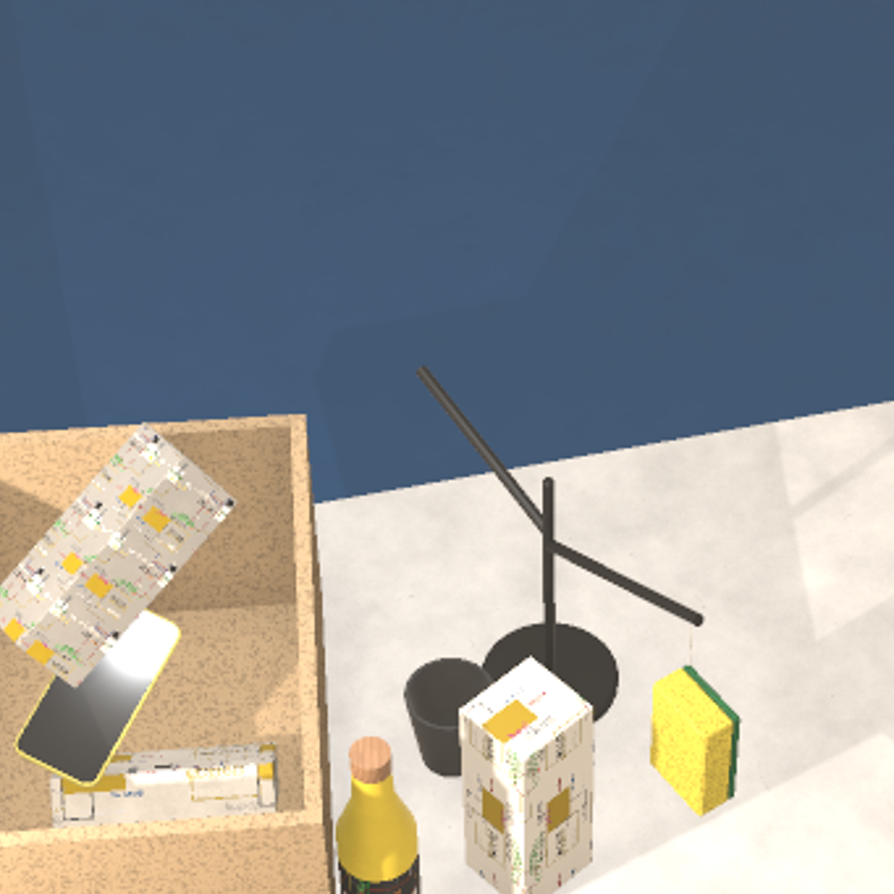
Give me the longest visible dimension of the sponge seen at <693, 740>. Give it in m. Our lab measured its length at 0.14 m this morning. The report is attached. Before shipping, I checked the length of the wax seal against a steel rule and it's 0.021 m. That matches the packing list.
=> 0.14 m.
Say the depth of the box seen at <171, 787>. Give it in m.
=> 2.92 m.
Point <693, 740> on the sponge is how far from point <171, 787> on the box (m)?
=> 0.53 m.
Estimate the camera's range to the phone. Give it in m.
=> 2.94 m.
